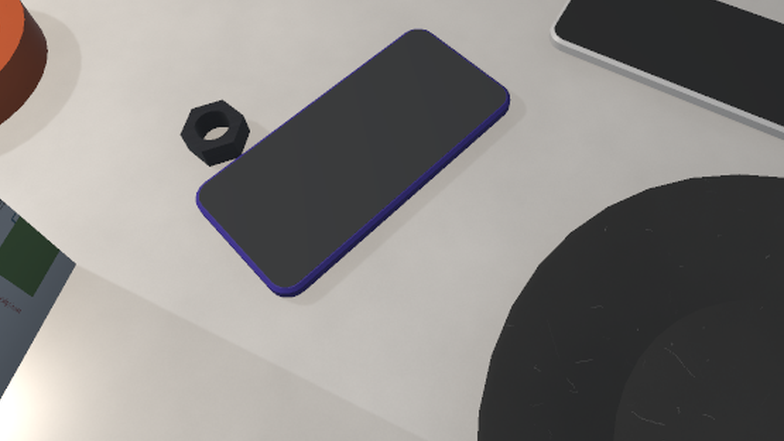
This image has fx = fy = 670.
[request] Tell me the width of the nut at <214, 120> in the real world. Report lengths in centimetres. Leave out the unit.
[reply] 2.9
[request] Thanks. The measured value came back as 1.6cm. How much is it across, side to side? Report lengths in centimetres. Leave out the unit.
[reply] 1.6
